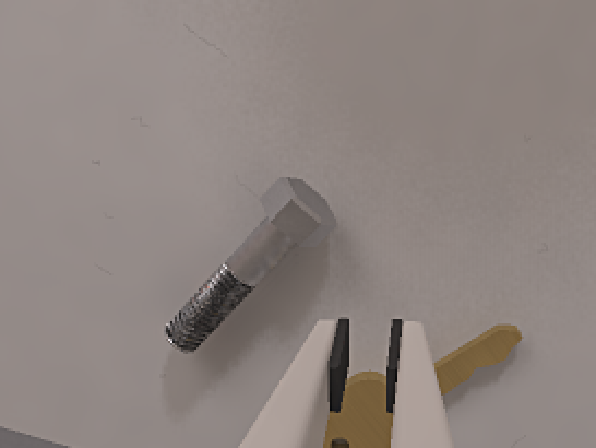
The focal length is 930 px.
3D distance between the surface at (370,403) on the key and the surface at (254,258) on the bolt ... 1.7 inches.
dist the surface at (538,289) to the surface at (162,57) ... 3.4 inches.
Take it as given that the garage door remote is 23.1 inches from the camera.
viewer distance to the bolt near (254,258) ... 7.1 inches.
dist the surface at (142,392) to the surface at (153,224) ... 1.5 inches.
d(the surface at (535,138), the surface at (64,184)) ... 3.6 inches.
